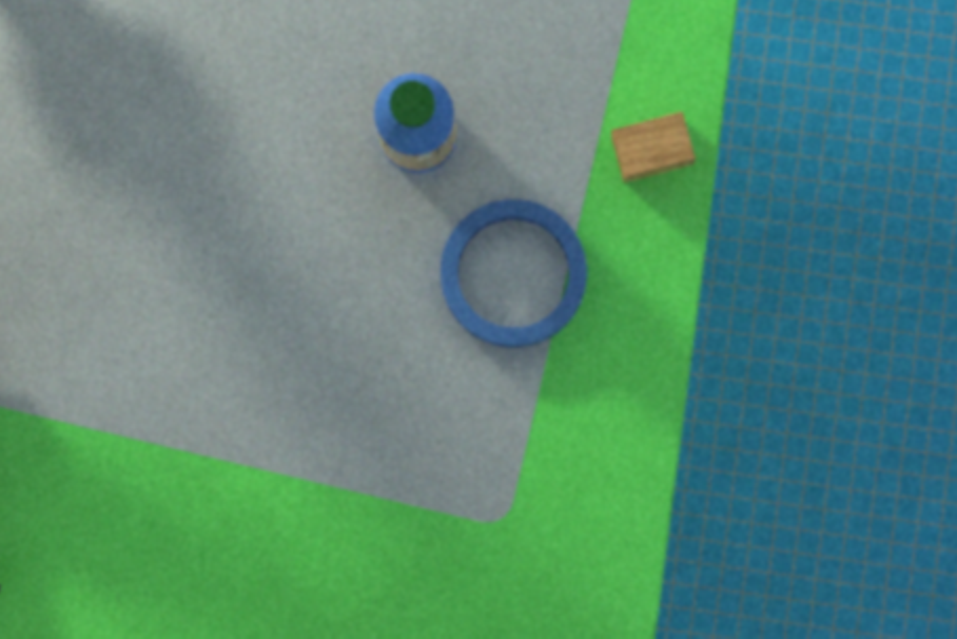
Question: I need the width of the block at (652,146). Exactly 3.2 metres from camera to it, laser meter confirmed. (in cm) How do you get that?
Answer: Distance from the camera = 320.0 cm (from the question)
Edges: (618, 156), (687, 138)
Apparent size = √((687 − 618)² + (156 − 138)²) = 71 px
Focal length ≈ 4680 px
Real size = distance from the camera × apparent size / focal length = 320.0 × 71 / 4680 = 4.9 cm
